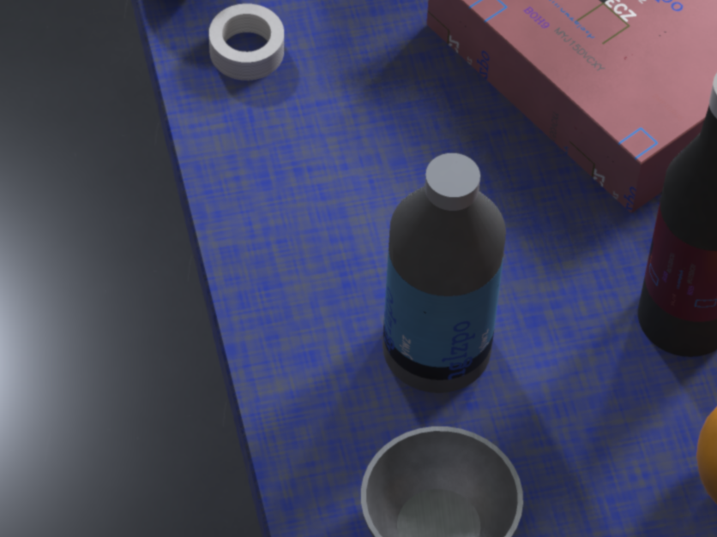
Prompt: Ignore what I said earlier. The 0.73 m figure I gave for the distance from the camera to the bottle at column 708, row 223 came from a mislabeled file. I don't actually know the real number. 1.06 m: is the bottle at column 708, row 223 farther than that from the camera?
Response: Yes.

